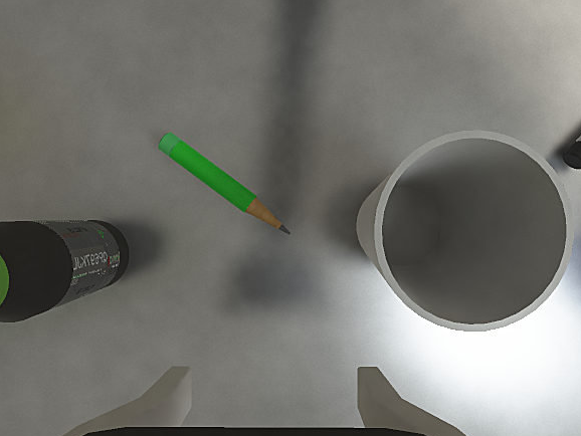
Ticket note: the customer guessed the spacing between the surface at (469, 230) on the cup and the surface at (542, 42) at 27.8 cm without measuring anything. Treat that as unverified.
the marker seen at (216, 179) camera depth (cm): 23.2
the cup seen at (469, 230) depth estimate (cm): 21.5
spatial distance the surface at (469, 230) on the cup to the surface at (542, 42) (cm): 13.7
